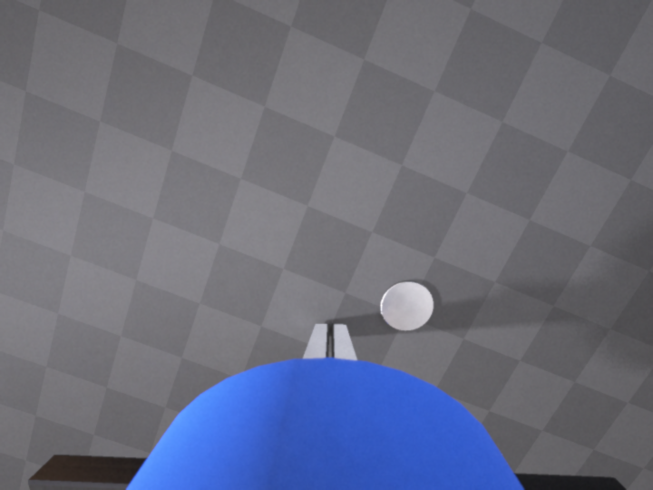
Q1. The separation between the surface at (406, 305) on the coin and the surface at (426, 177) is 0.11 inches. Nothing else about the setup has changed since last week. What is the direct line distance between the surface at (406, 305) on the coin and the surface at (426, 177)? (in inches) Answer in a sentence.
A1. That 0.11 inches doesn't fit this picture. I'd estimate 2.2 inches.

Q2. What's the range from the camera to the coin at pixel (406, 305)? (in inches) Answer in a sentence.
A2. I'd estimate 4.4 inches.

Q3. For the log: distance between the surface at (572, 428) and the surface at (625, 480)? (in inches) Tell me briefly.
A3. Close to 1.8 inches.

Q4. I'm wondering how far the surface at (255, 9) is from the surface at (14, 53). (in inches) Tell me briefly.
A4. About 3.6 inches.

